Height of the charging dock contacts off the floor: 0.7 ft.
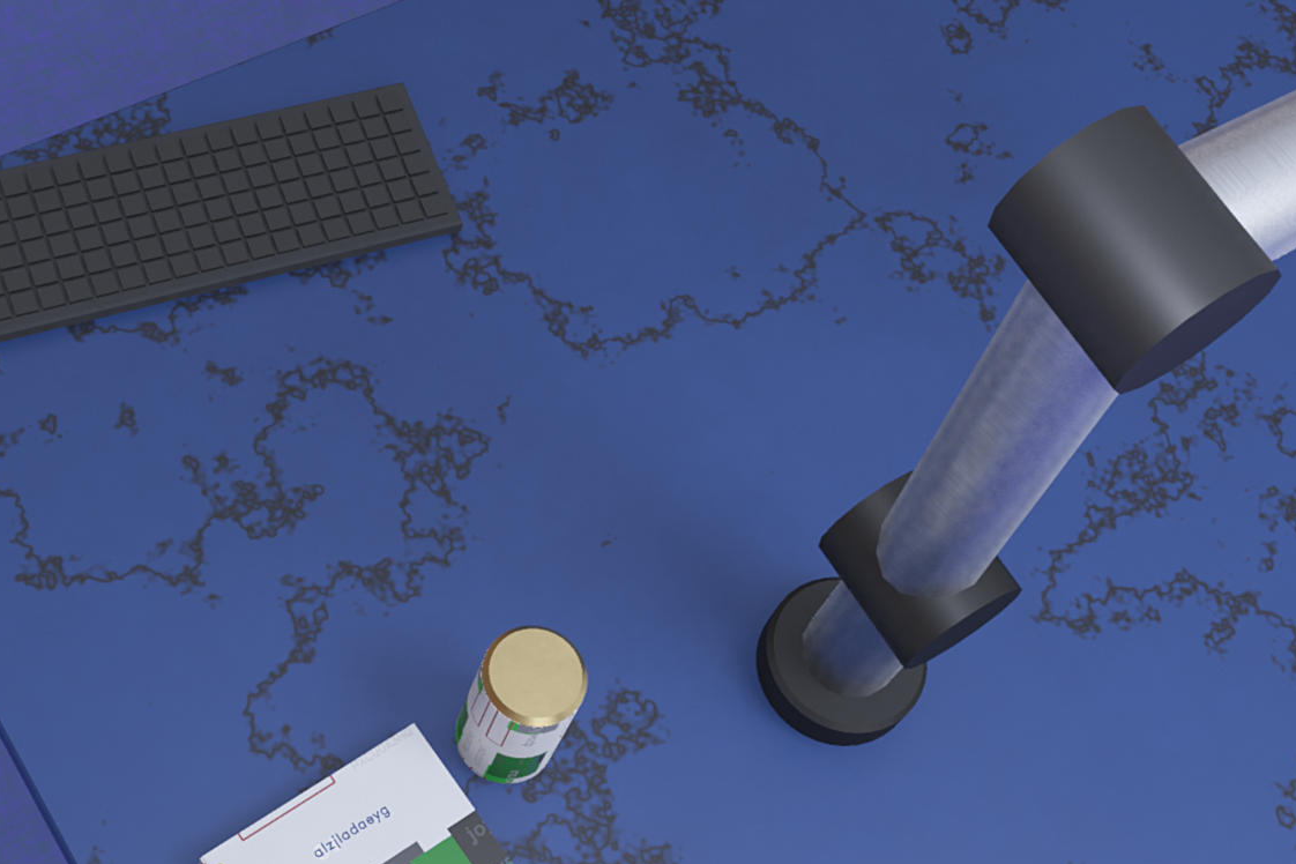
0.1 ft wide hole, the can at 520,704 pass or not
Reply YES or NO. NO
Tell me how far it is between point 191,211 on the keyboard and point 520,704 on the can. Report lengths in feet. 1.5 ft
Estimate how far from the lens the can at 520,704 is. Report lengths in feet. 4.3 ft
